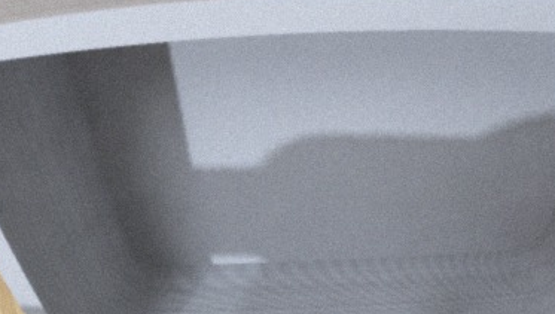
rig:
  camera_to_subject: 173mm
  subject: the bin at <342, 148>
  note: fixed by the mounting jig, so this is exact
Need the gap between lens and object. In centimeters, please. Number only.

17.3

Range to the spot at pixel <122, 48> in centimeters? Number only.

15.2

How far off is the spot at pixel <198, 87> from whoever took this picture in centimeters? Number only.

16

